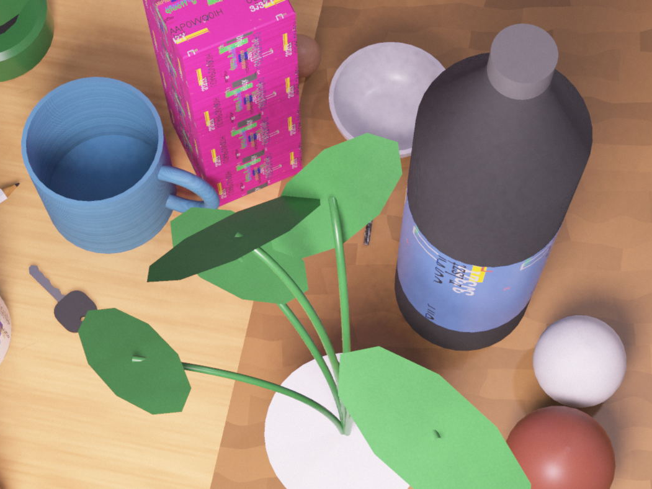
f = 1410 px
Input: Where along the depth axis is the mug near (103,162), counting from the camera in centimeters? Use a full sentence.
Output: The mug near (103,162) sits 94.2 centimeters from the camera.
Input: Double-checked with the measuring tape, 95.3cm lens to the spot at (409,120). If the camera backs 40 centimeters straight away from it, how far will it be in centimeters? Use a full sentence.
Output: That would be 135.3 centimeters.
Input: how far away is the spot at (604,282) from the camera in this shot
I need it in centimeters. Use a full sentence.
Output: The distance from the camera to the spot at (604,282) is 91.5 centimeters.
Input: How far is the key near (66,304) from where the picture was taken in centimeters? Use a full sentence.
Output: Relative to the camera, the key near (66,304) sits at a depth of 90.6 centimeters.
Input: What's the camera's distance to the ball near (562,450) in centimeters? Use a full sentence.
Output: The camera is separated from the ball near (562,450) by 80.8 centimeters.
